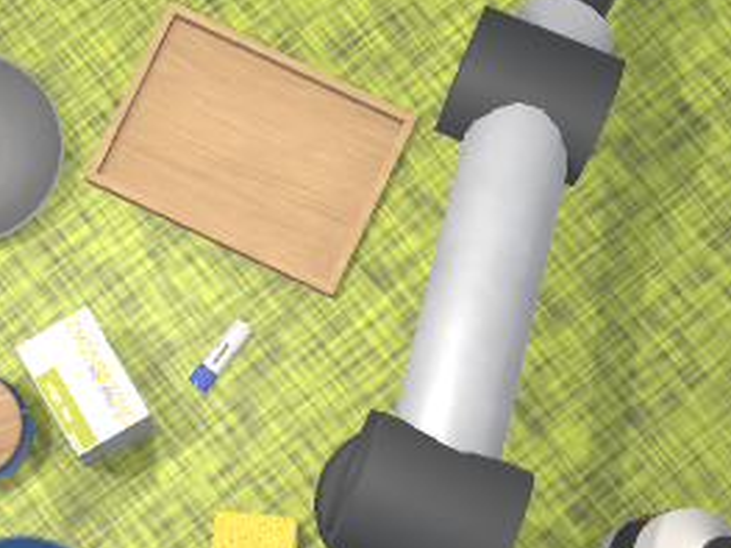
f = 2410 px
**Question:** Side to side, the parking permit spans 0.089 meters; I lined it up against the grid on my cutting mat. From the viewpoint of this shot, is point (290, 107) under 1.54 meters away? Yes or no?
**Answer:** No

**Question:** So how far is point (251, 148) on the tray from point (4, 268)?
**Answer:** Just about 0.23 meters.

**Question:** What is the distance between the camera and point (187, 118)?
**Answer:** I'd estimate 2.01 meters.

